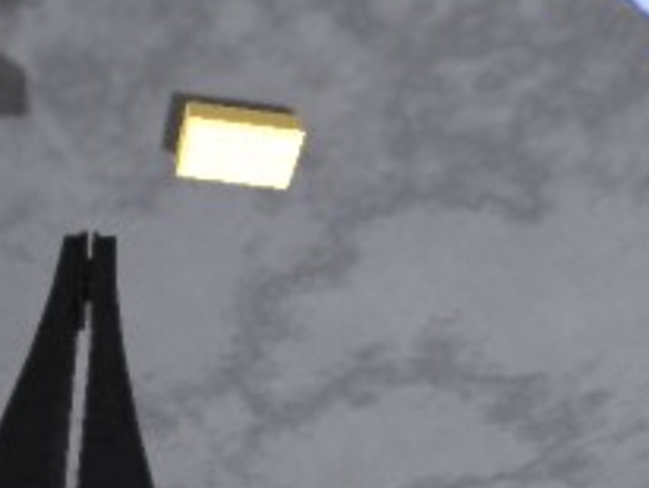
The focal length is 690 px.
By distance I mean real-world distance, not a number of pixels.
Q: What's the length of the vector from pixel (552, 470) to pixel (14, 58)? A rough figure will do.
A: Approx. 0.28 m
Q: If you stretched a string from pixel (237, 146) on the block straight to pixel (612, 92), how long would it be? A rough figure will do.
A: Approx. 0.11 m
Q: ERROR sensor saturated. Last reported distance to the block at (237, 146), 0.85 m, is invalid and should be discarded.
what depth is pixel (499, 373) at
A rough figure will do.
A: Approx. 0.29 m
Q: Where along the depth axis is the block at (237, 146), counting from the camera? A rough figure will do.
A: Approx. 0.19 m
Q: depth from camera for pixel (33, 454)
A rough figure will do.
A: Approx. 0.1 m
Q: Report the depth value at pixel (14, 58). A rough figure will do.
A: Approx. 0.17 m
